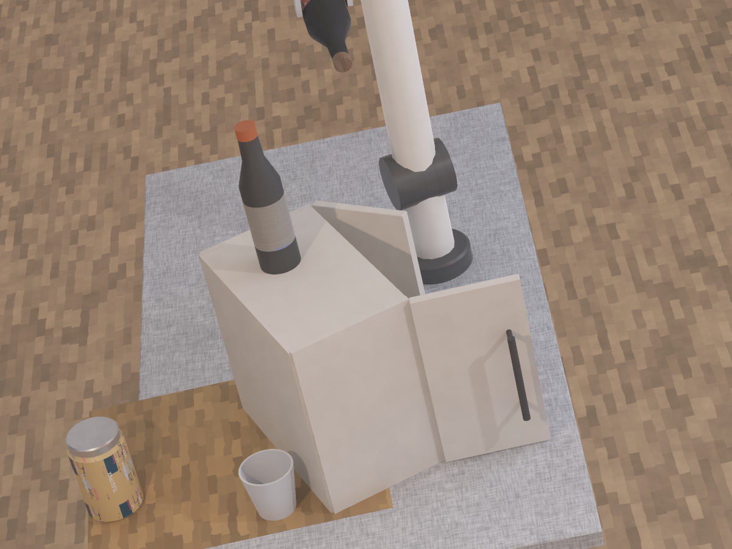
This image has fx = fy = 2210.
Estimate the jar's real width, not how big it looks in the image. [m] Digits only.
0.08
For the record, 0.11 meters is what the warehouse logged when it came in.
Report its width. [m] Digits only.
0.11
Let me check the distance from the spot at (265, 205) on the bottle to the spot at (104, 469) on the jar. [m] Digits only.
0.59
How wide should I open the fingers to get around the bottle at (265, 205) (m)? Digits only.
0.08
